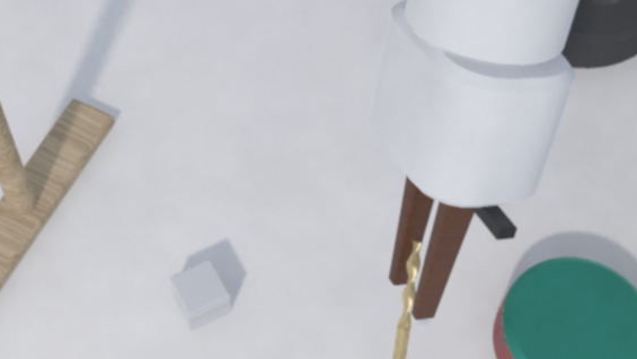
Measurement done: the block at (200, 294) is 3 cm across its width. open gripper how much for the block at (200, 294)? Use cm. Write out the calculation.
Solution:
Physical size ≈ 3.0 cm (as stated)
Answer: 3.0 cm
